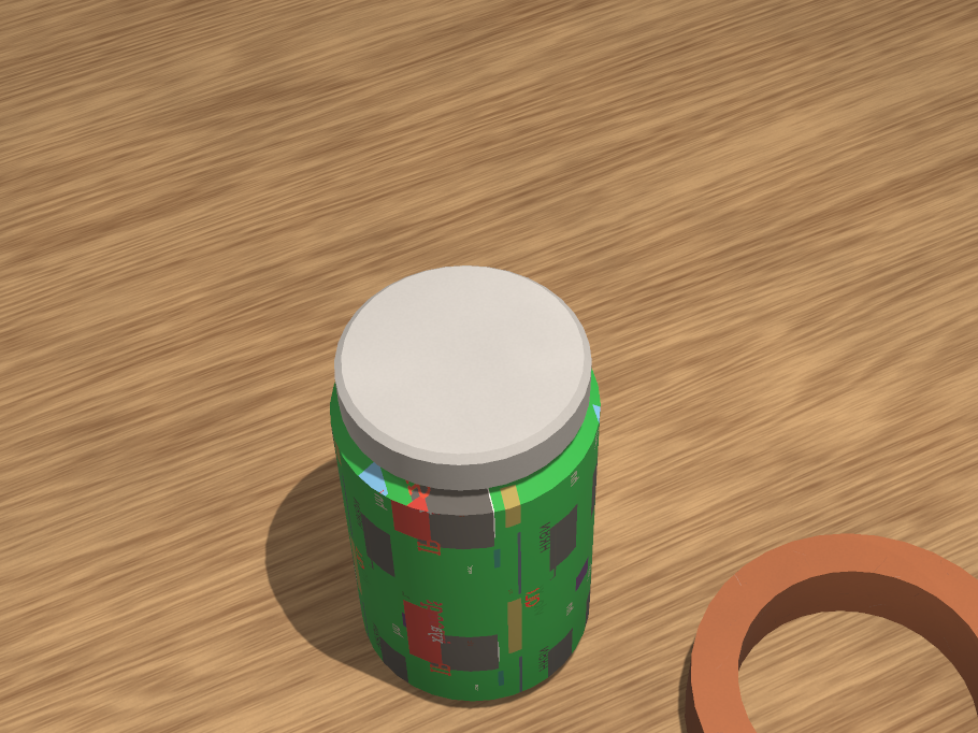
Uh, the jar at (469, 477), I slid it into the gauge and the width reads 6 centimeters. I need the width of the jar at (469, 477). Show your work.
Real span ≈ 6.0 cm (your figure)
Answer: 6.0 cm
